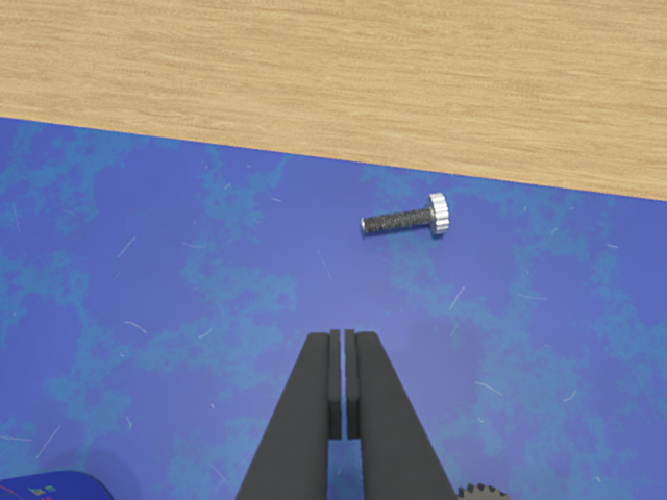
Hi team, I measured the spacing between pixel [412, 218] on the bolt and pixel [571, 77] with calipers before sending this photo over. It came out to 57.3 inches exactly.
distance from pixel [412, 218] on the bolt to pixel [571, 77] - 57.3 inches.
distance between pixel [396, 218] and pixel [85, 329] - 9.3 inches.
